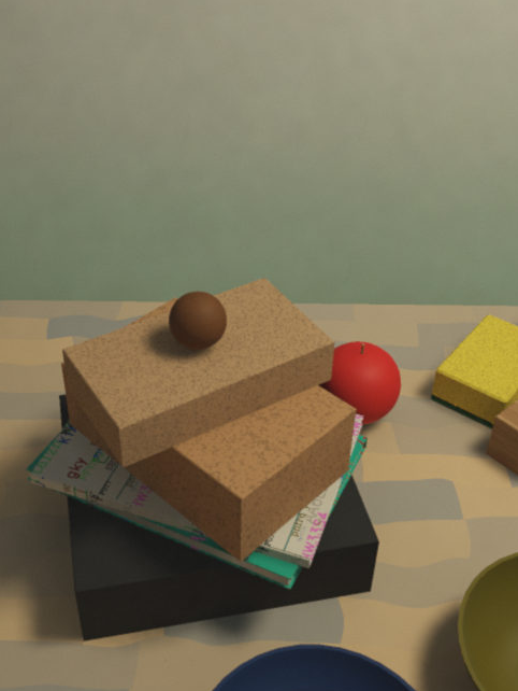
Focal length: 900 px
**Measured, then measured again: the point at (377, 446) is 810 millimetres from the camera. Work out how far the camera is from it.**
It's 810 millimetres away.

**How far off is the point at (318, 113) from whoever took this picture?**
The depth is 1032 millimetres.

